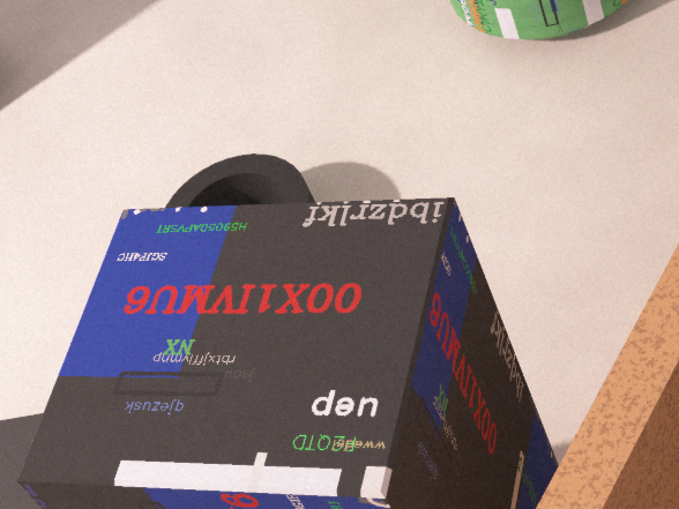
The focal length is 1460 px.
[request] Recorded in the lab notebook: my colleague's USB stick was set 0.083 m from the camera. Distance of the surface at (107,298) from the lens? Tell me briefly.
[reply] Close to 0.279 m.
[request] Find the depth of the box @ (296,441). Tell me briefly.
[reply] Roughly 0.243 m from the viewpoint.
